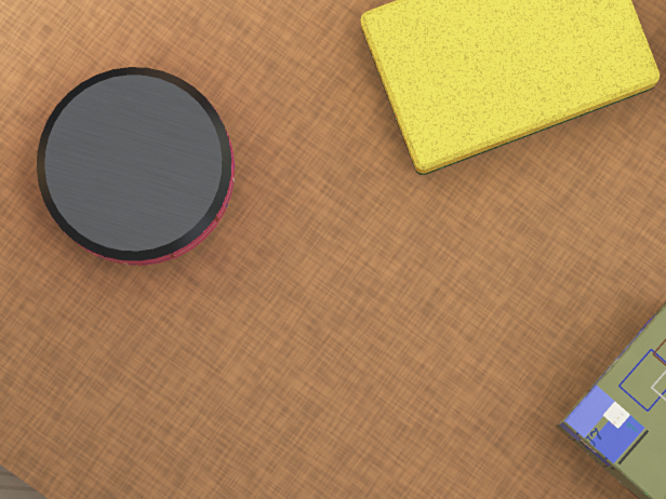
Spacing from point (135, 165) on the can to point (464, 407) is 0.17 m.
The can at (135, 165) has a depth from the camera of 1.38 m.
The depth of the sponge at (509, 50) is 1.39 m.
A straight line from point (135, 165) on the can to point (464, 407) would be 0.17 m long.
